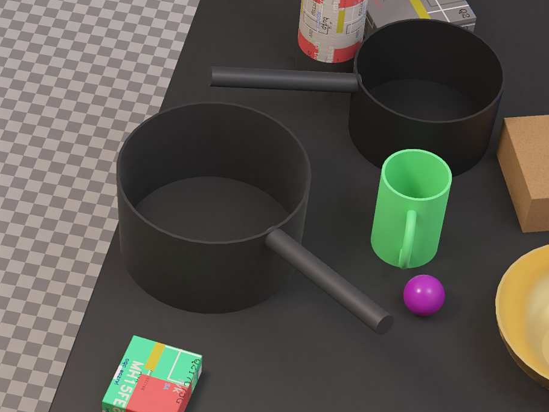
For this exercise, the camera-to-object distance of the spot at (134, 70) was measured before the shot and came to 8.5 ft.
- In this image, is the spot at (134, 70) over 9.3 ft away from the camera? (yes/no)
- No.
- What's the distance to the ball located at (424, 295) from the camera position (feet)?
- It's 4.8 ft away.
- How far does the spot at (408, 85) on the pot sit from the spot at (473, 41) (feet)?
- 0.3 ft
